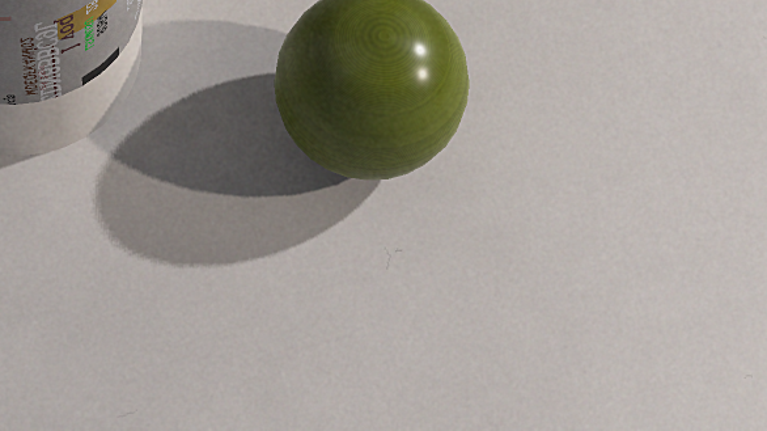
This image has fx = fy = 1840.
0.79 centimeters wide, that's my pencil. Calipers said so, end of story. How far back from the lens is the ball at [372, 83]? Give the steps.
Actual size ~ 6.4 cm
Edges: (303, 151), (439, 15)
Apparent size = sqrt((439 - 303)**2 + (151 - 15)**2) = 192 px
Depth = focal length * actual size / apparent size = 1840 * 6.4 / 192 = 61.3 cm
